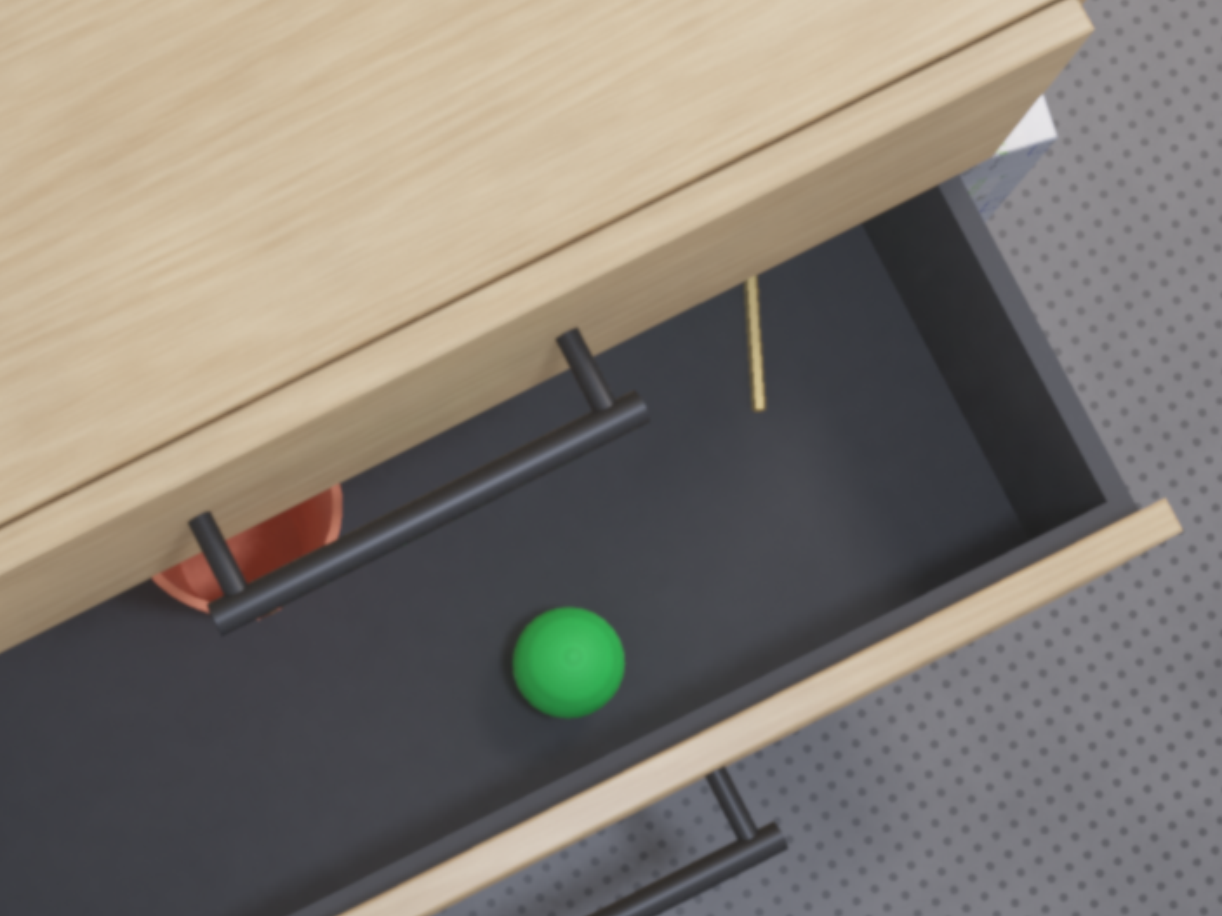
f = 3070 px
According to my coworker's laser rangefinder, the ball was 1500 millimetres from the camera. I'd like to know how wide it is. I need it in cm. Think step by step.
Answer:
Depth ≈ 150.0 cm (given)
Edge pixels: (529, 701), (607, 624)
Apparent span = √((607 - 529)² + (701 - 624)²) = 110 px
True span = depth · apparent span / focal length = 150.0 · 110 / 3070 = 5.4 cm
